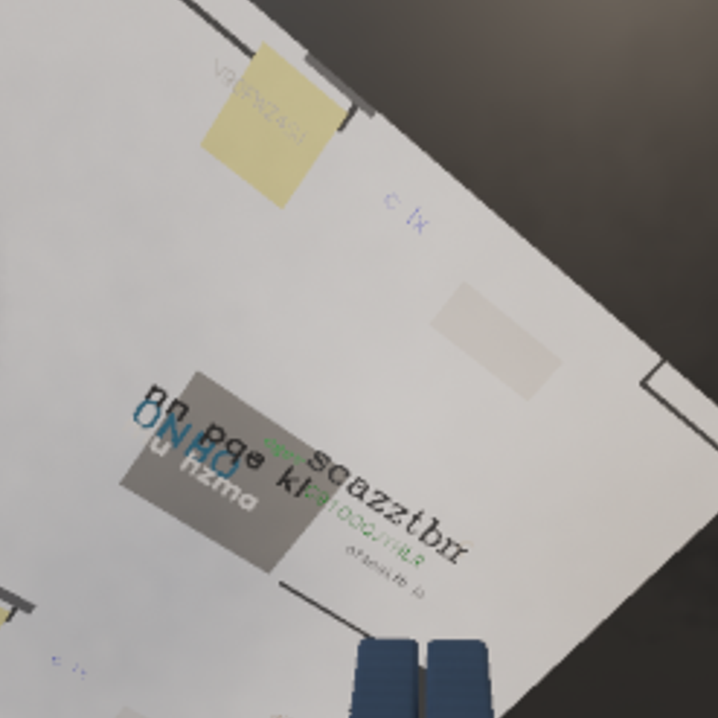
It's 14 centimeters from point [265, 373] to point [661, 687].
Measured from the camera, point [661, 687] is 22 centimeters away.
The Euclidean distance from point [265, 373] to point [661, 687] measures 14 centimeters.
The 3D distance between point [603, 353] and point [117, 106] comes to 11.2 centimeters.
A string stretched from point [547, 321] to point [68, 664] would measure 15.3 centimeters.
